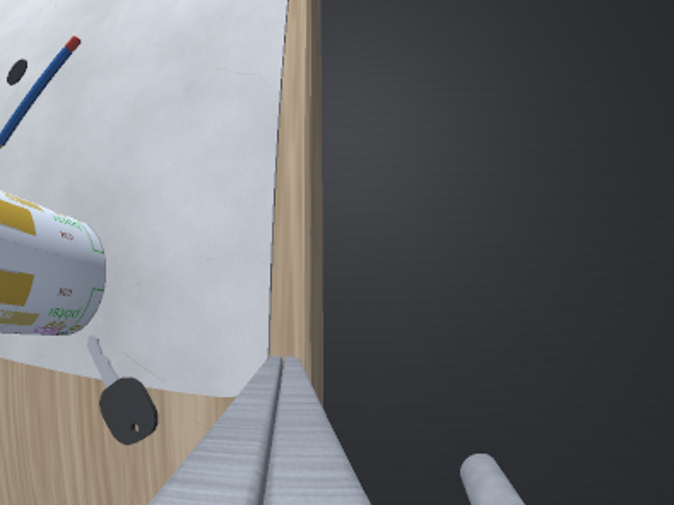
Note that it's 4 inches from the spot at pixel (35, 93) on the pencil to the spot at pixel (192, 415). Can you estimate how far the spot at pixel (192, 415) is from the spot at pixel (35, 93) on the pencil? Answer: I get 4 inches.
